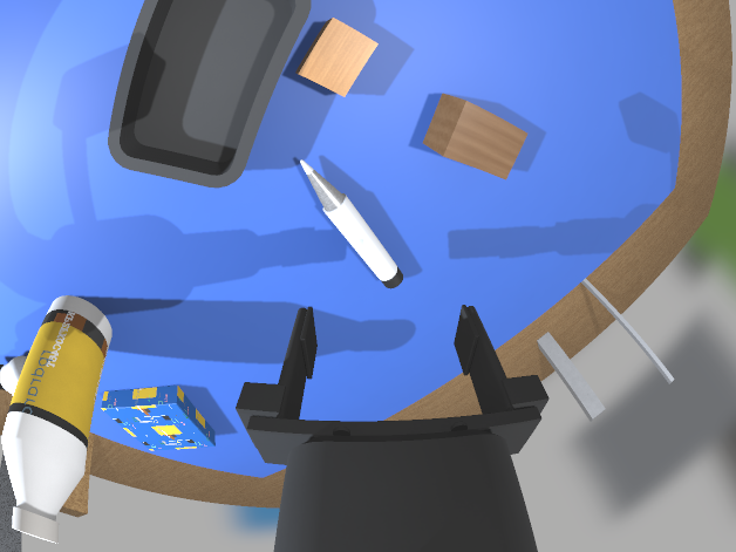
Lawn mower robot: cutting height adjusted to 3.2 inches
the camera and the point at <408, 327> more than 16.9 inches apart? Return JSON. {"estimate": false}
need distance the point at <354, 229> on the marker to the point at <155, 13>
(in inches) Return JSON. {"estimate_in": 6.2}
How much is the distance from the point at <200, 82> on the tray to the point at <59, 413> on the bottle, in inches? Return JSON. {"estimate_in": 7.7}
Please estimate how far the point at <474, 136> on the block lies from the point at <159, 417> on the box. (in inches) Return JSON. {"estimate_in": 13.8}
